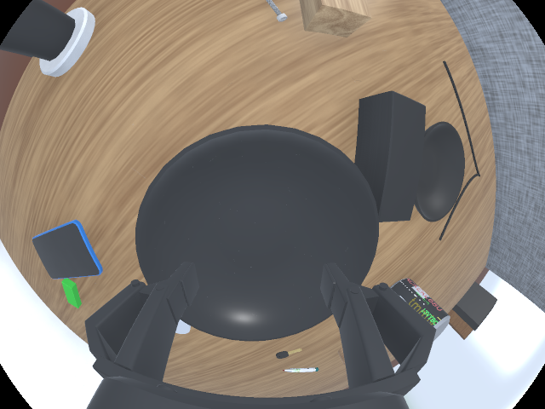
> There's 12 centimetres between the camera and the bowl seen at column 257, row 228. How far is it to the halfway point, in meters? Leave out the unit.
0.06
